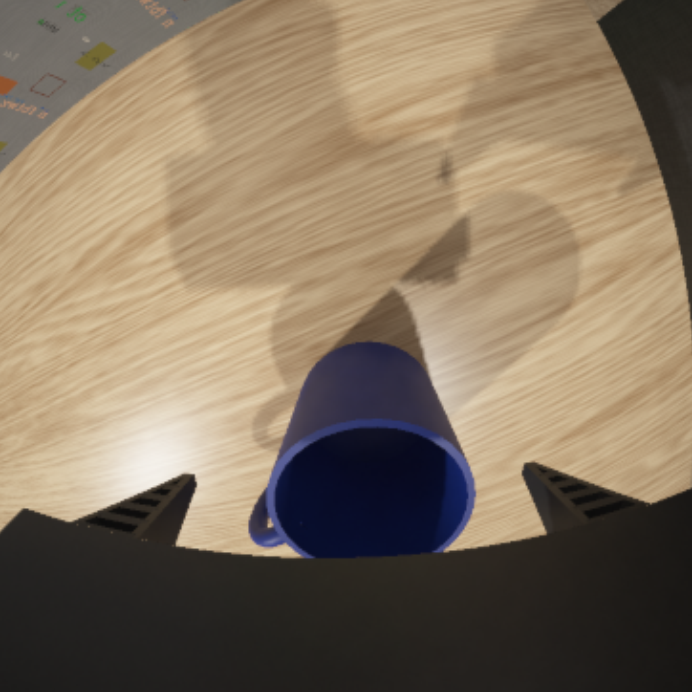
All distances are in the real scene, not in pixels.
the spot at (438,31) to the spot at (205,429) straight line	278 mm
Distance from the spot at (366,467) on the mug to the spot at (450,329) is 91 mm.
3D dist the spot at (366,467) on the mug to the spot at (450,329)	91 mm
